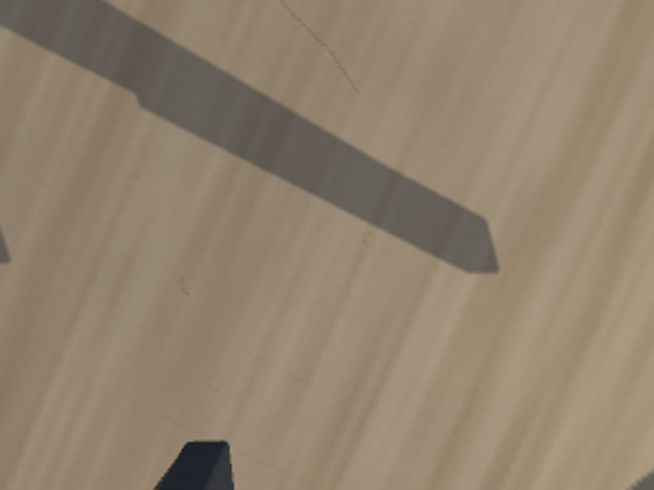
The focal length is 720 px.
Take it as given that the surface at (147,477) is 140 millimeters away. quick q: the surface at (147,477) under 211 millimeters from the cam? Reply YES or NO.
YES
